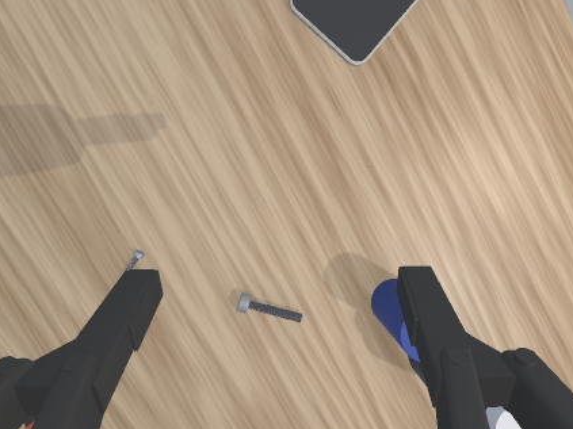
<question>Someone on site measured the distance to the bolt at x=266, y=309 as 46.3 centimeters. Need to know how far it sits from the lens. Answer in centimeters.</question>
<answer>46.3 cm</answer>
